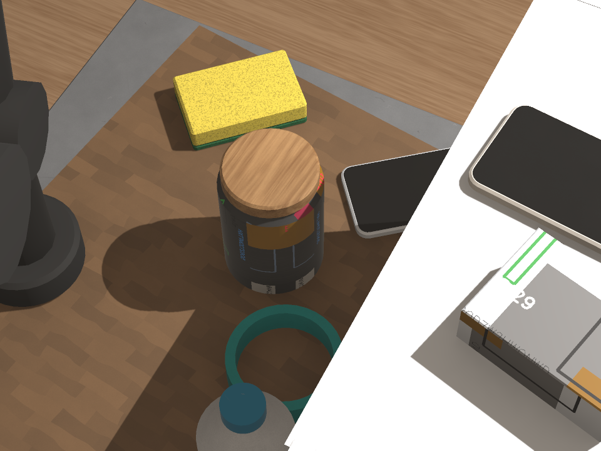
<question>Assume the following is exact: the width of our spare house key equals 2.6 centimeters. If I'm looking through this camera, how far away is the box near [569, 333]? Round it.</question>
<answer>About 66 centimeters.</answer>
